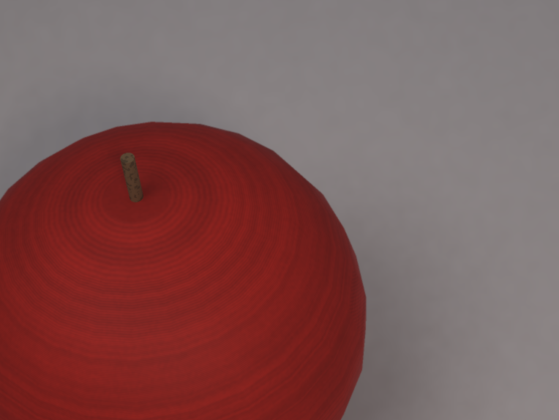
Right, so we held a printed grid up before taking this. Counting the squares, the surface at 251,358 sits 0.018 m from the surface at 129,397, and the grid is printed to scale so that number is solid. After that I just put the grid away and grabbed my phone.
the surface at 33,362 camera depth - 0.161 m
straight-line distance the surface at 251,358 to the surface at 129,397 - 0.018 m
